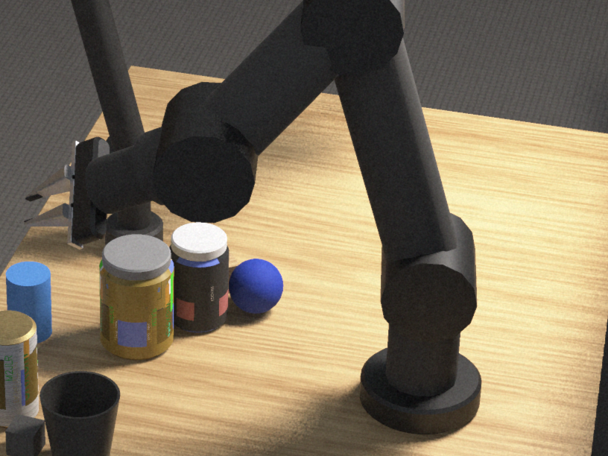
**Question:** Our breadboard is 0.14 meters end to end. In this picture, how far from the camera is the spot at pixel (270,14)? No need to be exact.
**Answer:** around 5.3 meters

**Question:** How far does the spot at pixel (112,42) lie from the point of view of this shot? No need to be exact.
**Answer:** around 2.9 meters

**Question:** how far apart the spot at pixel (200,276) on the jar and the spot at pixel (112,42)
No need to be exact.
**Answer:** around 0.3 meters

